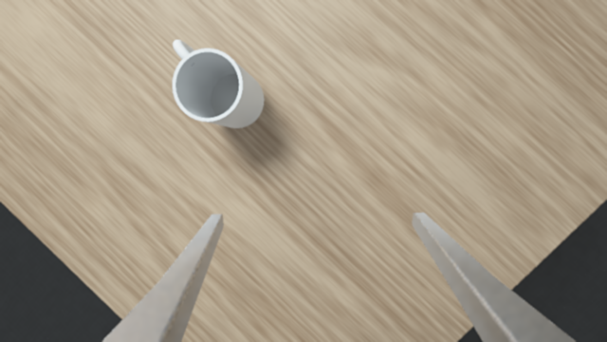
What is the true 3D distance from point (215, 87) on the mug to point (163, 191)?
Somewhere around 14.6 cm.
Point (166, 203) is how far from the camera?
It's about 45.7 cm away.
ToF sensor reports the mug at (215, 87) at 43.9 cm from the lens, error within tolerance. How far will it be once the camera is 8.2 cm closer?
Going by the figure you gave, it's 35.7 cm.
